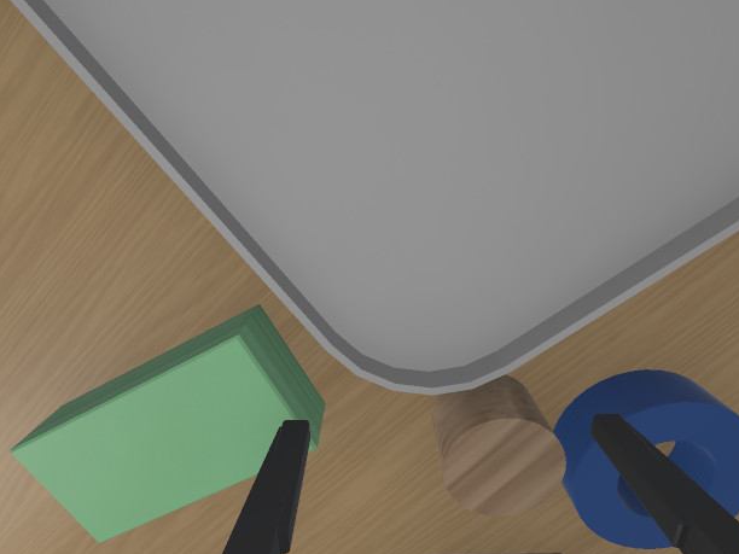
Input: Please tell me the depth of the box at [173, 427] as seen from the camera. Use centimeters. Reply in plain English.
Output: Approximately 12.6 cm.
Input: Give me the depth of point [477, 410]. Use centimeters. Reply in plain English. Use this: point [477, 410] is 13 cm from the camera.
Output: It's 13 cm, as stated.
